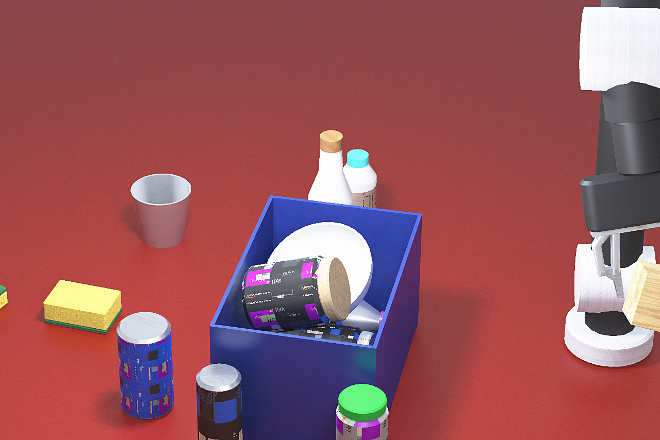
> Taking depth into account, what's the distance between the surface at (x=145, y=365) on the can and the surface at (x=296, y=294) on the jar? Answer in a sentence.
Measured point to point, the surface at (x=145, y=365) on the can and the surface at (x=296, y=294) on the jar are 21 cm apart.
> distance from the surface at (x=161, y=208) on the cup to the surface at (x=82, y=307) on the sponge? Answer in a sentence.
The 3D distance between the surface at (x=161, y=208) on the cup and the surface at (x=82, y=307) on the sponge comes to 21 cm.
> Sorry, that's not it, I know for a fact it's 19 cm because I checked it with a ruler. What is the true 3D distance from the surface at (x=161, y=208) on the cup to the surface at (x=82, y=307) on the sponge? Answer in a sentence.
The 3D distance between the surface at (x=161, y=208) on the cup and the surface at (x=82, y=307) on the sponge comes to 19 cm.
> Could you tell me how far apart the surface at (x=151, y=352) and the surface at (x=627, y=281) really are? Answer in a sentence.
The 3D distance between the surface at (x=151, y=352) and the surface at (x=627, y=281) comes to 55 cm.
